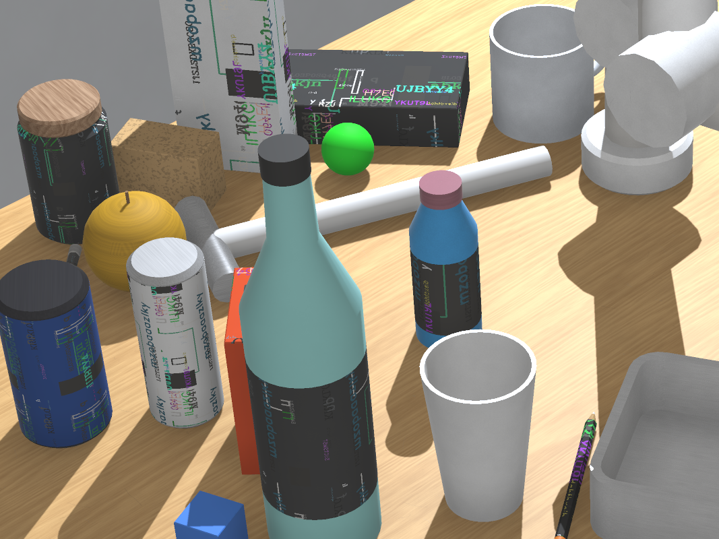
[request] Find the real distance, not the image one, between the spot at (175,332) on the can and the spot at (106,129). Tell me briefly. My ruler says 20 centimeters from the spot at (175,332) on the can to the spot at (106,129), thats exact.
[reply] Straight line: 20 centimeters.
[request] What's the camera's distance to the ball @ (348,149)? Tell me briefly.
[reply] 133 centimeters from the camera.
